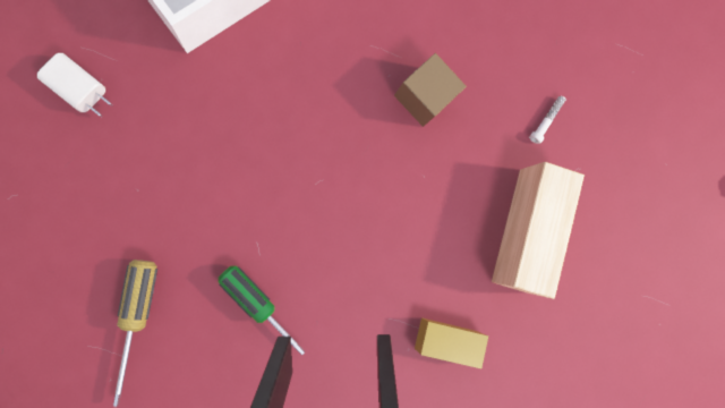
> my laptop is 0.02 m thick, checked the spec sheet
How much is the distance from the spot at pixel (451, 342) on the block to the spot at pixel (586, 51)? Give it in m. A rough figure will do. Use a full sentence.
Between the spot at pixel (451, 342) on the block and the spot at pixel (586, 51), the distance is 0.33 m.
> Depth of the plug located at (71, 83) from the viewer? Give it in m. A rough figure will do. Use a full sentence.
Relative to the camera, the plug located at (71, 83) sits at a depth of 0.41 m.
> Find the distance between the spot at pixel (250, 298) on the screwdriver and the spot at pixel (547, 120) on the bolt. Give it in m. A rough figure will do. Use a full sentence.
Between the spot at pixel (250, 298) on the screwdriver and the spot at pixel (547, 120) on the bolt, the distance is 0.33 m.
